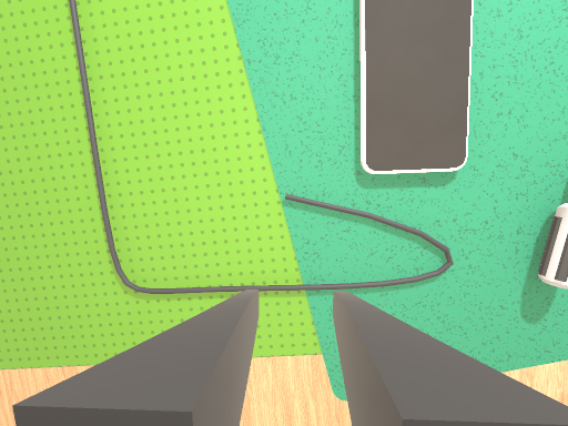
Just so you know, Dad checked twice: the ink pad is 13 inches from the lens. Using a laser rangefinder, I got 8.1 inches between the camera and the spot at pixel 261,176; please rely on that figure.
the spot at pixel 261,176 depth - 8.1 inches
